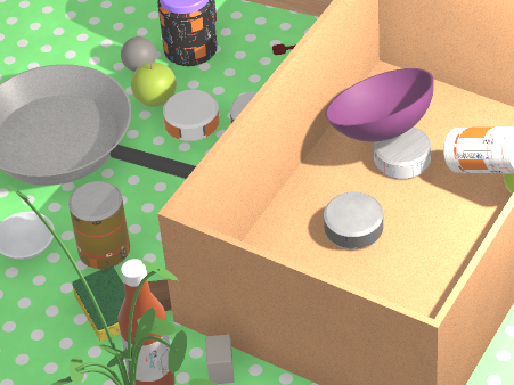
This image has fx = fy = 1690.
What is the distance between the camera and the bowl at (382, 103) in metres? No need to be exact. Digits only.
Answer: 2.6
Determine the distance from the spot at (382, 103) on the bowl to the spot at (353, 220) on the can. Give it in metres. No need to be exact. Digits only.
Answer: 0.2
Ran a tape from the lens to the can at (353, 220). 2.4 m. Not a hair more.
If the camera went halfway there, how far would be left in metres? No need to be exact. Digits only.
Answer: 1.2
